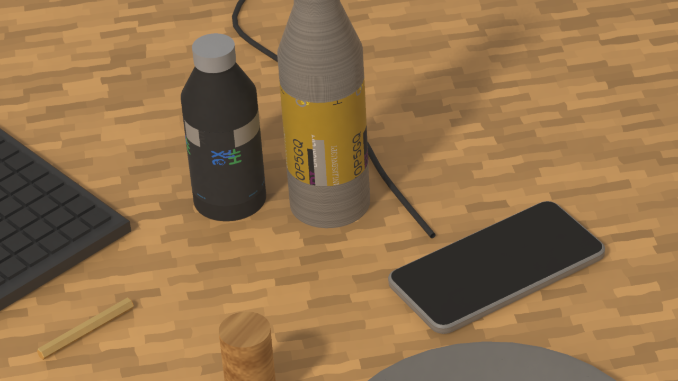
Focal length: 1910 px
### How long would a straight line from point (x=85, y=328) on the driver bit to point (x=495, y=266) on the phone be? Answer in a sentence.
In the real scene, point (x=85, y=328) on the driver bit and point (x=495, y=266) on the phone are separated by 0.29 m, point to point.

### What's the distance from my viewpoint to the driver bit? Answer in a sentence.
In camera coordinates, the driver bit has a depth of 1.32 m.

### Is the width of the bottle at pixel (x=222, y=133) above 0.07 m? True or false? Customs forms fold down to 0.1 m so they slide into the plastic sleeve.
false

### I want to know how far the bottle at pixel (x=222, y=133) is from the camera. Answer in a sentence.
Relative to the camera, the bottle at pixel (x=222, y=133) sits at a depth of 1.36 m.

